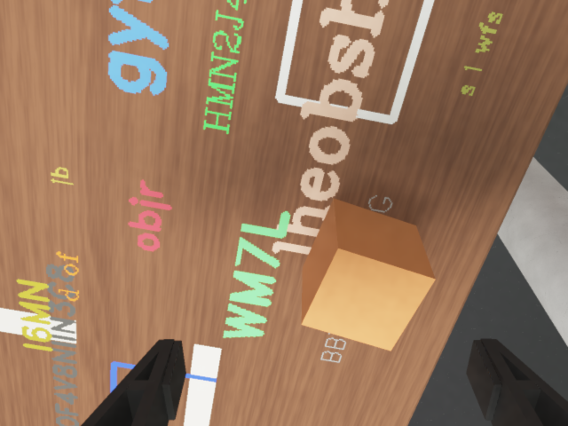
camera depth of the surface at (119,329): 0.241 m.
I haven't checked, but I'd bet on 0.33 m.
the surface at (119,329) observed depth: 0.241 m.
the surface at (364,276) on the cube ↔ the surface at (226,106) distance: 0.079 m.
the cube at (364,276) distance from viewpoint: 0.175 m.
